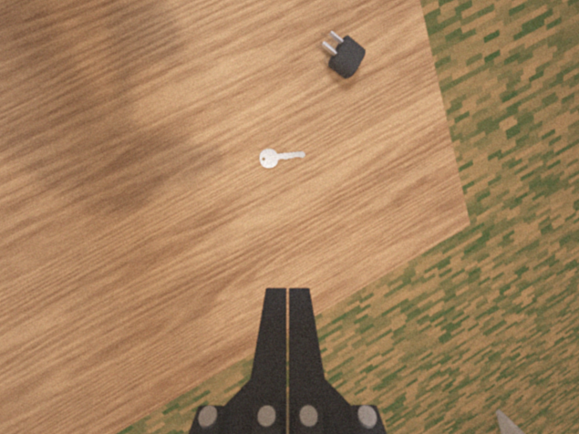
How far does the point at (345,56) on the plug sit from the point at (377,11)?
7.6 centimeters or so.

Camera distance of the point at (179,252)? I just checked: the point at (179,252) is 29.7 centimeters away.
29.7 centimeters from the camera.

